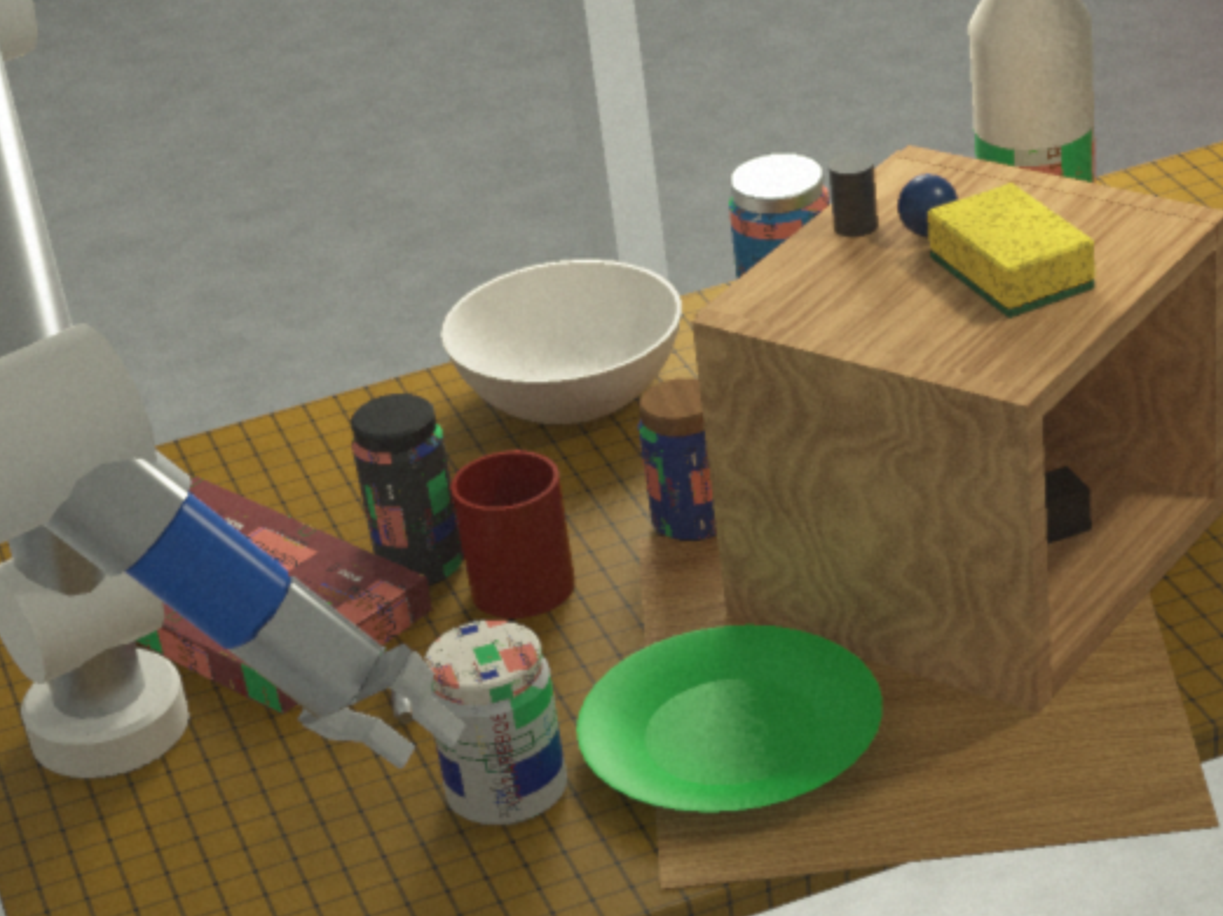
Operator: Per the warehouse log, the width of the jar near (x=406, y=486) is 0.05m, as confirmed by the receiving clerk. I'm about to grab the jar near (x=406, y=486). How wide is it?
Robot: It's 0.05m, as stated.
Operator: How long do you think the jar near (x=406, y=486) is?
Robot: 0.11m.
